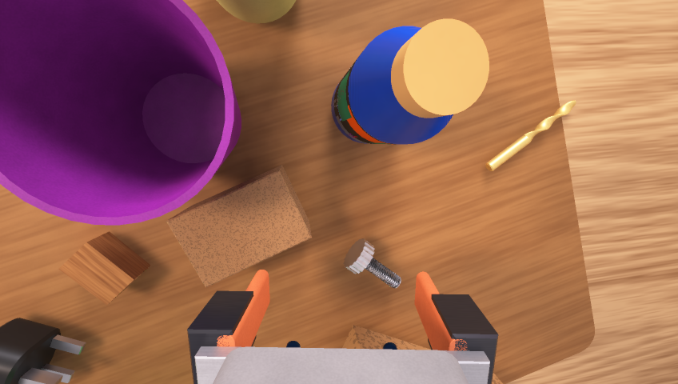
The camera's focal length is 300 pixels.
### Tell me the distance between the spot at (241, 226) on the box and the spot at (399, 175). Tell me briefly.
My estimate is 116mm.

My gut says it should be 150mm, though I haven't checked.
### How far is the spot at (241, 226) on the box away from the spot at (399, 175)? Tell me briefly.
approx 116mm

